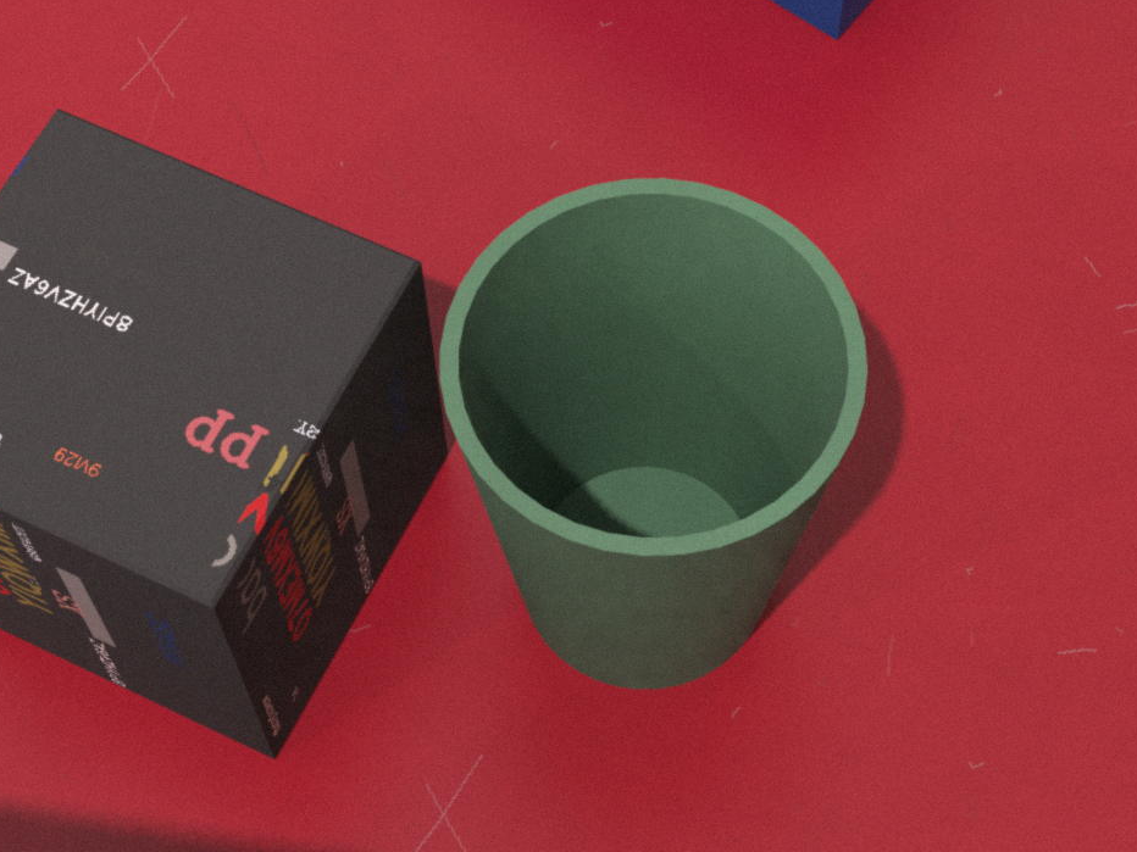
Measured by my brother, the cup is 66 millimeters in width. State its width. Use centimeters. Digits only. 6.6
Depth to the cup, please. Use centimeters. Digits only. 43.6
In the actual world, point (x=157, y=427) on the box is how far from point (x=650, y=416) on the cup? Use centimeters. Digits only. 10.2
